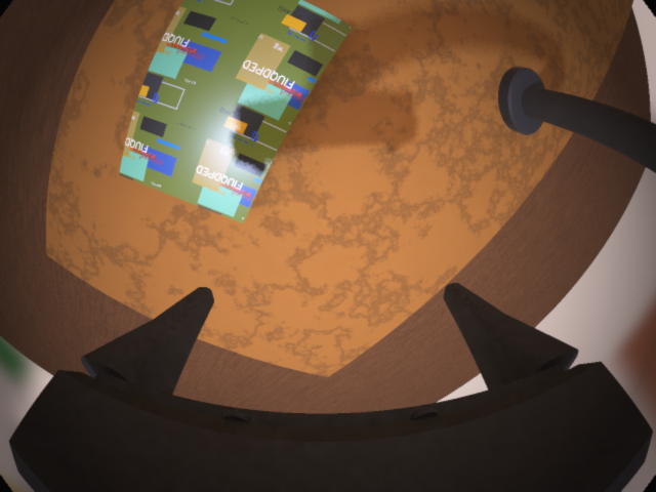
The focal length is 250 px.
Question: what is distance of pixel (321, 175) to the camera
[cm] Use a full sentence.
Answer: Relative to the camera, pixel (321, 175) sits at a depth of 23.8cm.

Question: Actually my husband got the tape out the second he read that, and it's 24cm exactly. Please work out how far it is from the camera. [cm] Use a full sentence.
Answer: The z-distance from the camera to pixel (321, 175) is 24cm.

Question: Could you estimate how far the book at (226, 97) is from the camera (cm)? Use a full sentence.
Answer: The distance between the lens and the book at (226, 97) is 16.1cm.

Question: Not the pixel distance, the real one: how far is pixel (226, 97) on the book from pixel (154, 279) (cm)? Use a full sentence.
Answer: Going straight from pixel (226, 97) on the book to pixel (154, 279) covers 24.2cm.

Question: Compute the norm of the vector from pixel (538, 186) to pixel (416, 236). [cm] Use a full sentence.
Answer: As the crow flies, pixel (538, 186) to pixel (416, 236) is 177.2cm.

